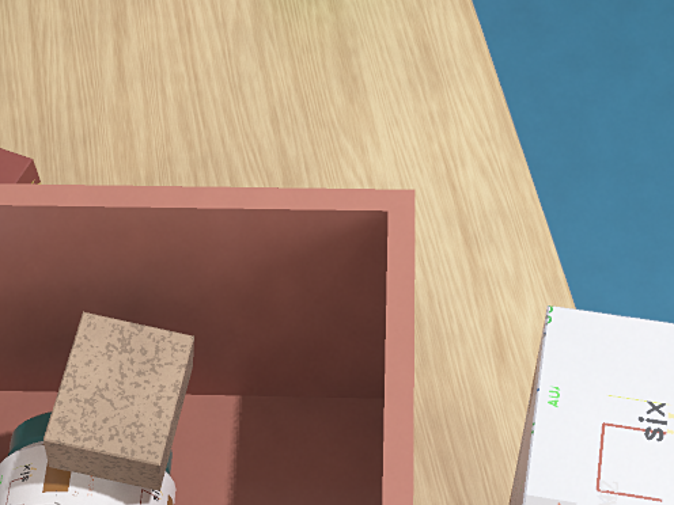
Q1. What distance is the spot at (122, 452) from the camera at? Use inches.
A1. 22.6 inches

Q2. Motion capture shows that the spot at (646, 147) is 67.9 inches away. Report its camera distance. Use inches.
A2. 67.9 inches

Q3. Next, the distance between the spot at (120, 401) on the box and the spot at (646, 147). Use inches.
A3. 49.4 inches

